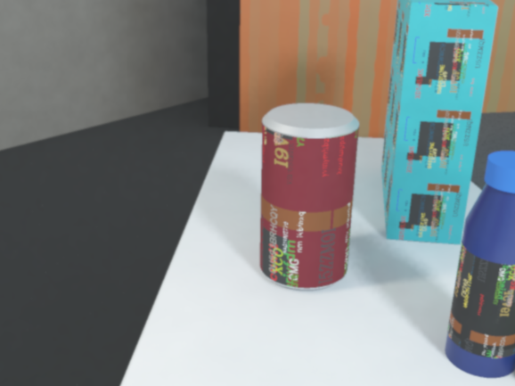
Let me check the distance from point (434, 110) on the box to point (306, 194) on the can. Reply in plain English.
That's roughly 13.4 cm.
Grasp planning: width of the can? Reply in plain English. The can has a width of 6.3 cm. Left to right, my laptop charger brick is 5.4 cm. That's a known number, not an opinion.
6.3 cm wide.
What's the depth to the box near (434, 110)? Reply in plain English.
51 cm from the camera.
